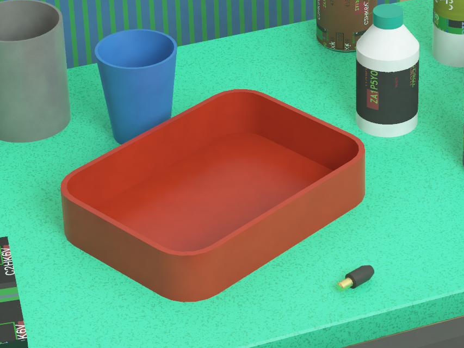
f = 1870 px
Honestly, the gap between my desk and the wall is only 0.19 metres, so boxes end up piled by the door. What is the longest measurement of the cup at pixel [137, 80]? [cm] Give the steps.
Depth ≈ 185.3 cm
Opposite edges: (131, 29), (153, 127)
Size in pixels = √((153 − 131)² + (127 − 29)²) = 100 px
Actual size = depth × size in pixels ÷ focal length = 185.3 × 100 ÷ 1870 = 9.9 cm
